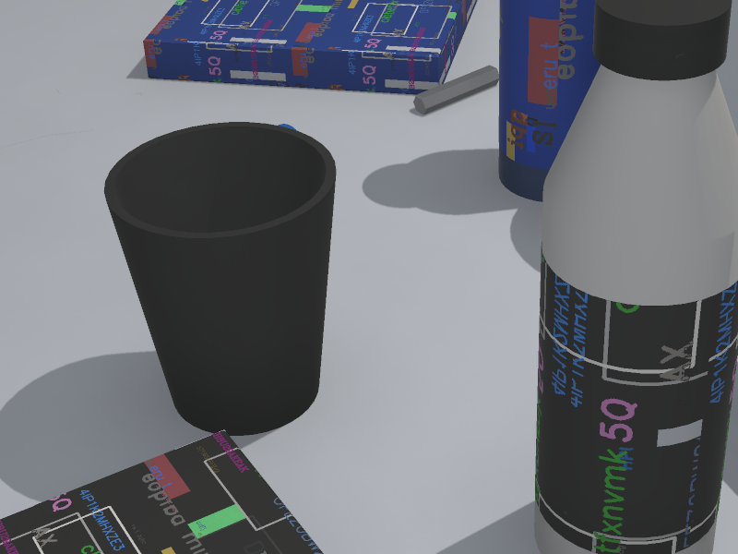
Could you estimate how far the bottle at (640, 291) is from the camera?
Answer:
32.8 centimeters
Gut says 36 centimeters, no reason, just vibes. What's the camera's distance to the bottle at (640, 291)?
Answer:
32.8 centimeters
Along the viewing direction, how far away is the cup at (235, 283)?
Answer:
40.7 centimeters
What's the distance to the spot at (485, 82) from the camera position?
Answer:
64 centimeters
